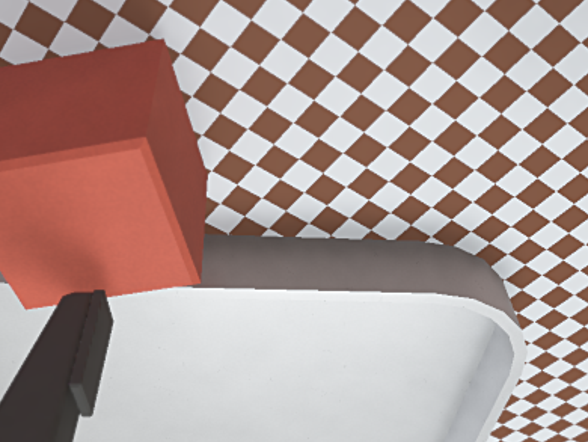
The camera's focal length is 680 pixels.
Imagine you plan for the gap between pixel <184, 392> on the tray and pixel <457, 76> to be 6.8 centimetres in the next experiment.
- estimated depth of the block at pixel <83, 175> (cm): 12.8
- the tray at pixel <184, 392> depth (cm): 24.2
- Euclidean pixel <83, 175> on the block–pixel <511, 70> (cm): 10.2
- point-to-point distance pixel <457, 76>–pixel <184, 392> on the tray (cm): 14.6
